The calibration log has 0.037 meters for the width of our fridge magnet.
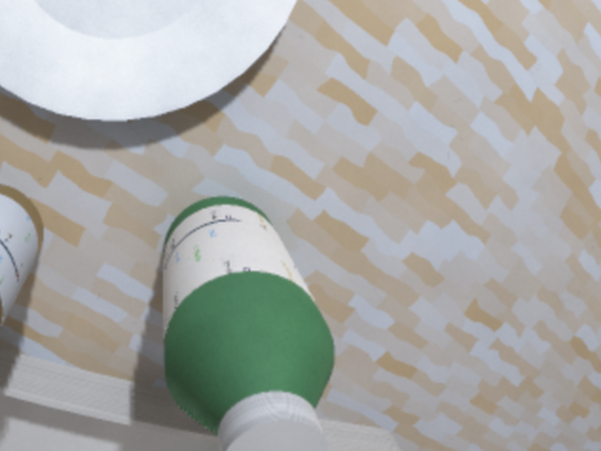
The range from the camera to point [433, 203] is 0.3 meters.
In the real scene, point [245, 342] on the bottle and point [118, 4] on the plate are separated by 0.164 meters, point to point.
